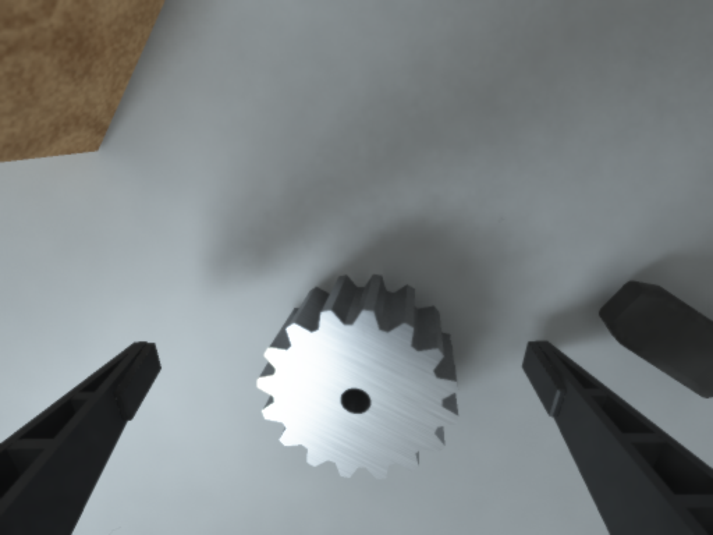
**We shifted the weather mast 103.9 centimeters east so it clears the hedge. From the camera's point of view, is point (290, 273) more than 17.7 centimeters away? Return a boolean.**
False

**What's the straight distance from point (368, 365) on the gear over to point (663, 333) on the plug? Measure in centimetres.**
Around 6.9 centimeters, point to point.

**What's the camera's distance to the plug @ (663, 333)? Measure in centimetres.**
Roughly 9.7 centimeters.

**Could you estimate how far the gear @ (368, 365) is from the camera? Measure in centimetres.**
It's 9.7 centimeters away.

